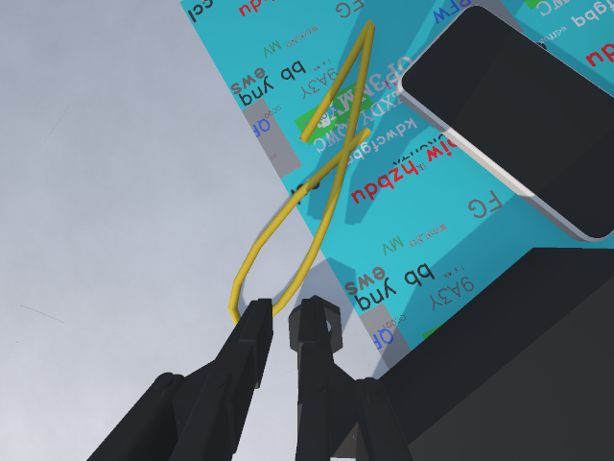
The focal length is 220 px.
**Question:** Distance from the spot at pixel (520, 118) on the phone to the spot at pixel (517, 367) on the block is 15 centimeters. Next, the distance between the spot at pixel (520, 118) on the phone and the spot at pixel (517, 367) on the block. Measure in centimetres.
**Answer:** 15

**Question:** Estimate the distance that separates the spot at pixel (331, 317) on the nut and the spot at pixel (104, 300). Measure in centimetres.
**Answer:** 18.9

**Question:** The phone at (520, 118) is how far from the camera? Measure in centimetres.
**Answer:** 14.3

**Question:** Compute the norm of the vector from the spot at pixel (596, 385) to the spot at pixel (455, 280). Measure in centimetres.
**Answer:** 6.9

